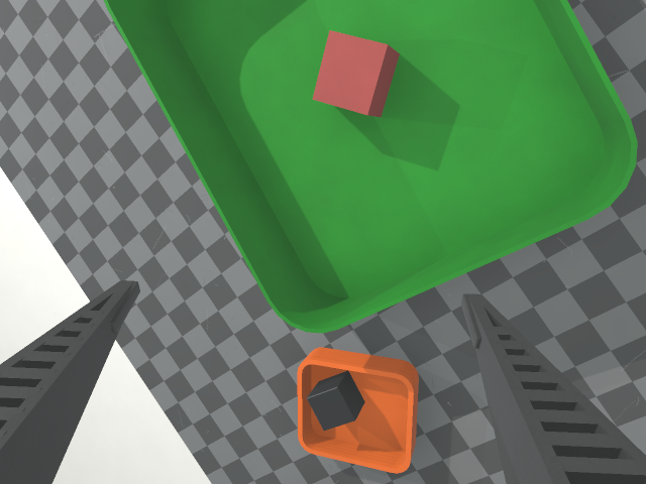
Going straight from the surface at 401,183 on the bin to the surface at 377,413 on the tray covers 18.7 centimetres.
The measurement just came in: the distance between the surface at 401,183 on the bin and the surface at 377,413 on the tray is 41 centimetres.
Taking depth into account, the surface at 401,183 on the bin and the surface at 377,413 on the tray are 41 centimetres apart.
